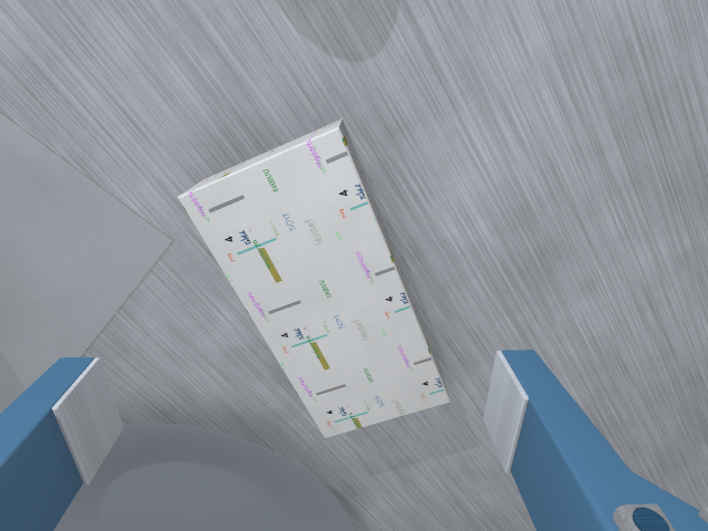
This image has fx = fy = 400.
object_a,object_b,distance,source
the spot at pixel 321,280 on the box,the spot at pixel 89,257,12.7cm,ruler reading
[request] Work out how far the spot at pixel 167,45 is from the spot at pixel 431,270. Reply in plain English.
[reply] 15.6cm
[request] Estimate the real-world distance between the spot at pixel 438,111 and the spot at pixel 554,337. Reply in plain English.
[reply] I get 14.1cm.
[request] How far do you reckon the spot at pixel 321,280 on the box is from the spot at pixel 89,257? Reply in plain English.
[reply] You said it's 12.7cm.
